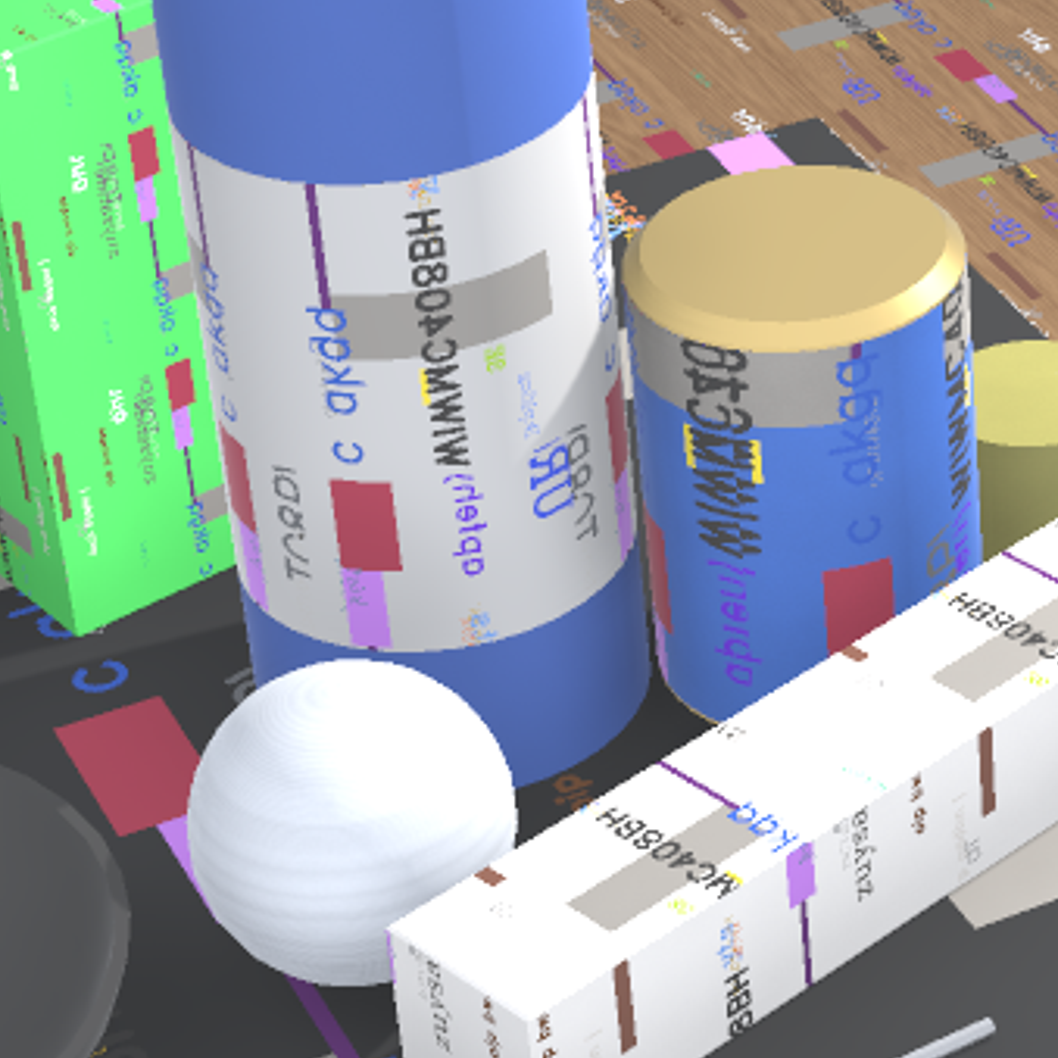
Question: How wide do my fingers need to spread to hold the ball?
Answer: 6.4 cm.

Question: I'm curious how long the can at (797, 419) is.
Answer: 10.7 cm.

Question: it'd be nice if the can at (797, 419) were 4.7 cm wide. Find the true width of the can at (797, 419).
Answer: 7.2 cm.

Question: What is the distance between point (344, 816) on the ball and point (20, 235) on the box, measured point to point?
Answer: 17.2 cm.

